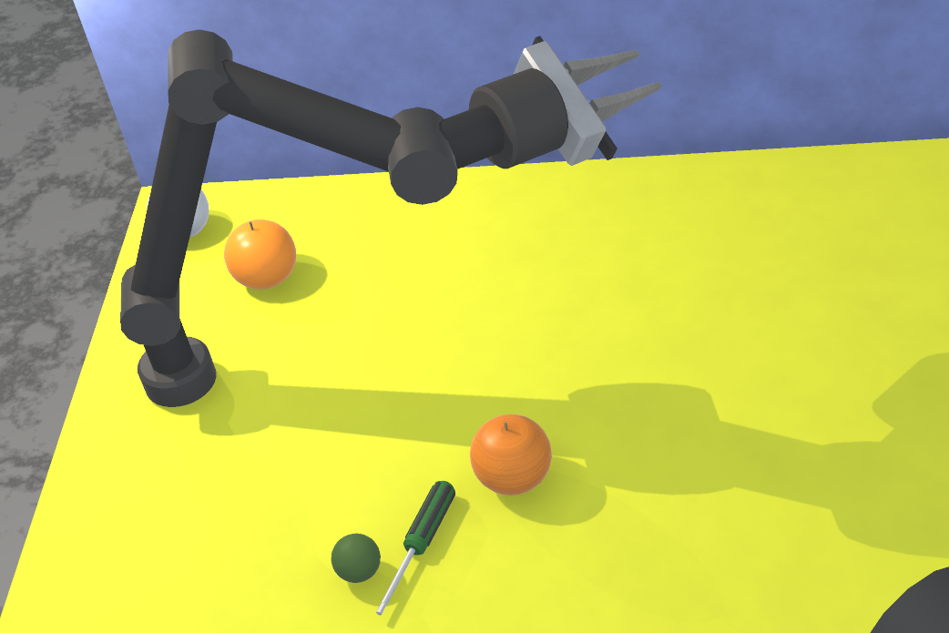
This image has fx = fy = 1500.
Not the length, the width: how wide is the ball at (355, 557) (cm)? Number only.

4

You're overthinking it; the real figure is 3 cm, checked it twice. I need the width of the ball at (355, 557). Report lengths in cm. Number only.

3

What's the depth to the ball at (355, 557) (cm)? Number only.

94

